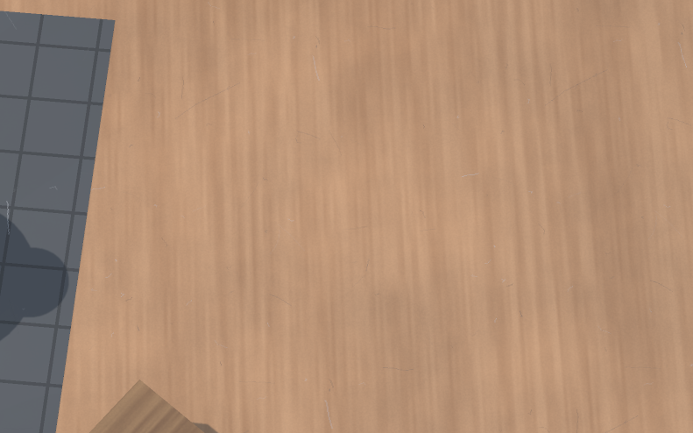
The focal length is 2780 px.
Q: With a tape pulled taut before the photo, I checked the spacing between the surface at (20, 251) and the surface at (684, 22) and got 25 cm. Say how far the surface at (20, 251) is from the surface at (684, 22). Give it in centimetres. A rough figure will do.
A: 25
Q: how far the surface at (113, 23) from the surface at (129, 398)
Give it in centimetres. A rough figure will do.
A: 16
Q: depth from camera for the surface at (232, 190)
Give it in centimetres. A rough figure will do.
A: 97
